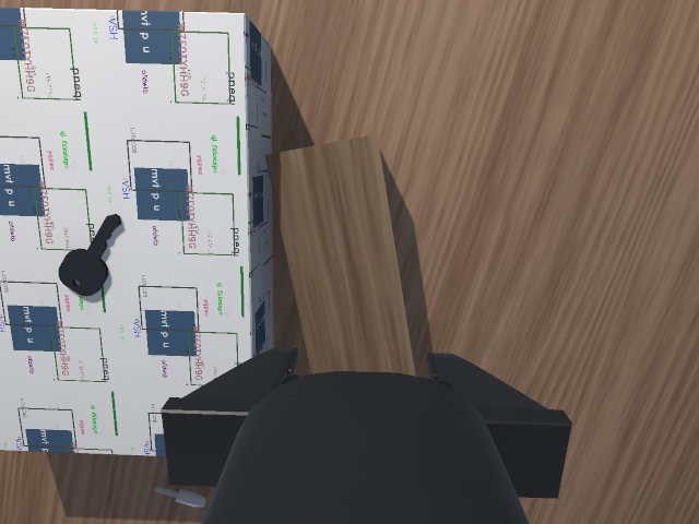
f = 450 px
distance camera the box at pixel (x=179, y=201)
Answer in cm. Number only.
23.6
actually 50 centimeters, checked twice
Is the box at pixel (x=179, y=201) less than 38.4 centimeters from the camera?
No.
